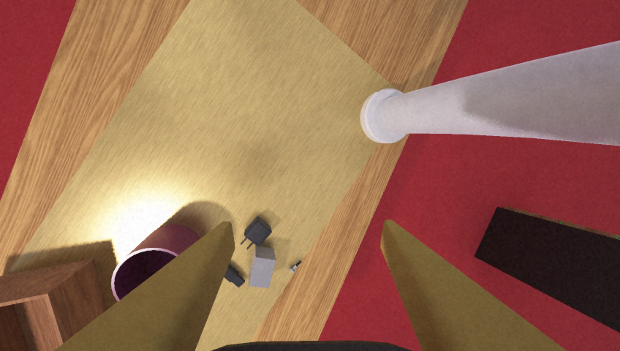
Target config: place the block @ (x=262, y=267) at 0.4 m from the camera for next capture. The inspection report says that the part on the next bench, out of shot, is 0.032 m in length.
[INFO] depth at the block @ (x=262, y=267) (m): 0.373
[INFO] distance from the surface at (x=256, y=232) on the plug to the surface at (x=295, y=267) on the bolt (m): 0.099
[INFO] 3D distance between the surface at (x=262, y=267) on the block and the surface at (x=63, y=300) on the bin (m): 0.235
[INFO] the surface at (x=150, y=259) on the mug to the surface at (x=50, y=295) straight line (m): 0.107
